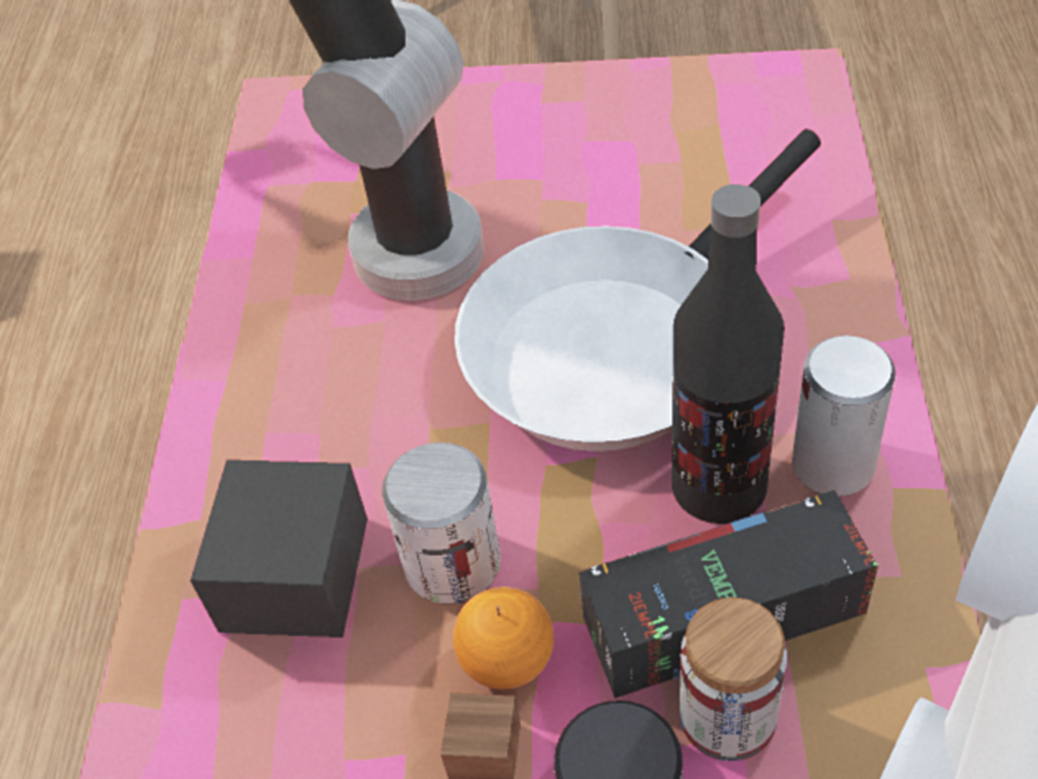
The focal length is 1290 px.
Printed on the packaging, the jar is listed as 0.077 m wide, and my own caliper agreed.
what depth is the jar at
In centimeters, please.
95.9

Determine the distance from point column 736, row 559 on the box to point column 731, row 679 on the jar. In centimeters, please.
15

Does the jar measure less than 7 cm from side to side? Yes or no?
No

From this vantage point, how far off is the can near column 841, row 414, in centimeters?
112.2

